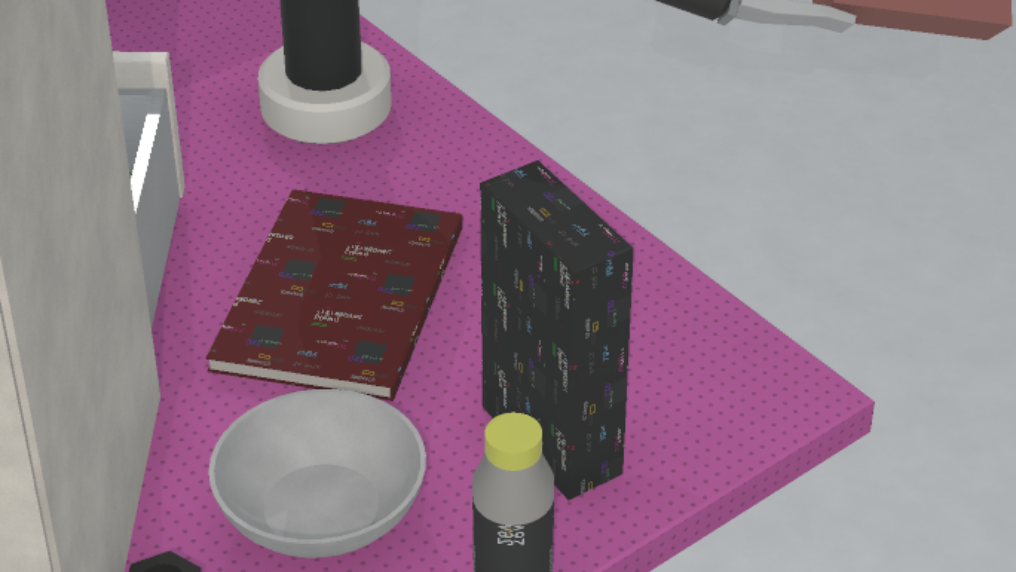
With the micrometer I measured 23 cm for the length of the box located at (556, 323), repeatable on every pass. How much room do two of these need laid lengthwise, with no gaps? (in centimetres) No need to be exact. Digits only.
46
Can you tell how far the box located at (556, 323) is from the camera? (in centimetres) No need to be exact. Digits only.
141
